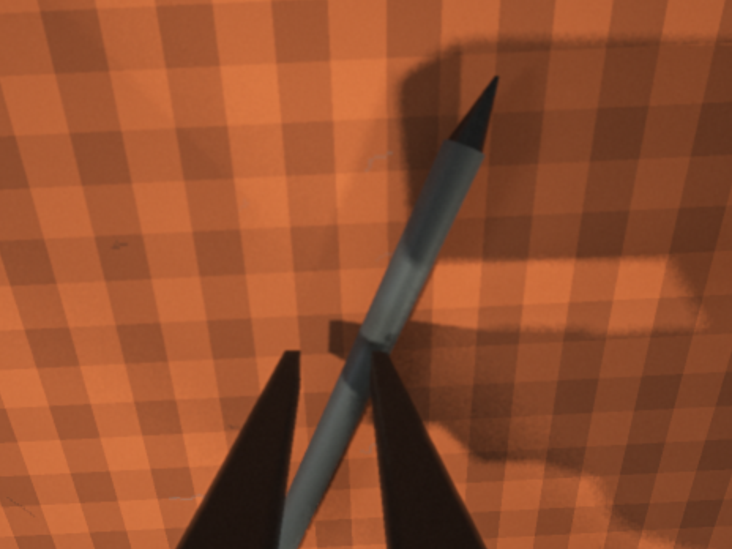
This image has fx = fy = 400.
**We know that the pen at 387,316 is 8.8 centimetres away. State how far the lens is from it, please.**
8.8 centimetres

